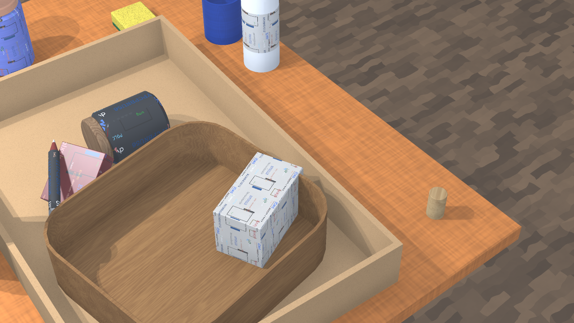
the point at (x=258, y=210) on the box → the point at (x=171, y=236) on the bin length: 0.144 m.
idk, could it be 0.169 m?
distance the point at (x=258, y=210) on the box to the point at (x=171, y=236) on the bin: 0.144 m.
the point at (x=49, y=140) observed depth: 1.319 m.
